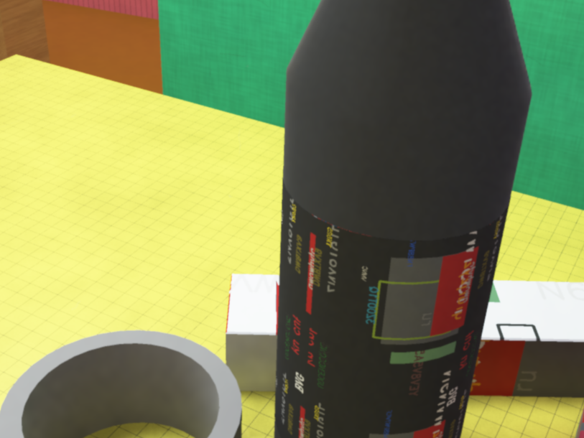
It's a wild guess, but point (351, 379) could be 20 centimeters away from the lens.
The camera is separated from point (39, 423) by 34 centimeters.
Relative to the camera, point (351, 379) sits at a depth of 28 centimeters.
